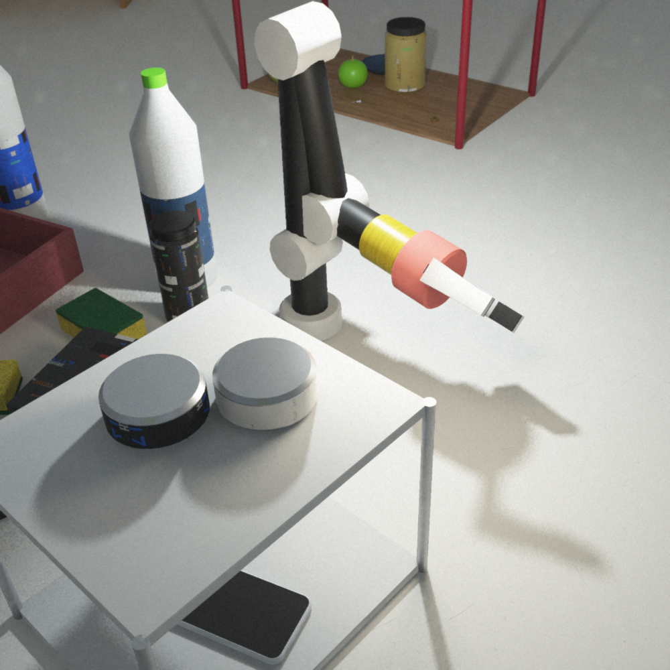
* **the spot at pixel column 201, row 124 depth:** 169 centimetres
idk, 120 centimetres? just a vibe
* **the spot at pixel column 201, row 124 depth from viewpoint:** 169 centimetres
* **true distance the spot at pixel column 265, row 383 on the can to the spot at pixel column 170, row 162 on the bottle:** 52 centimetres
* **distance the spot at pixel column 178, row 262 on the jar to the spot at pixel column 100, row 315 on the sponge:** 14 centimetres
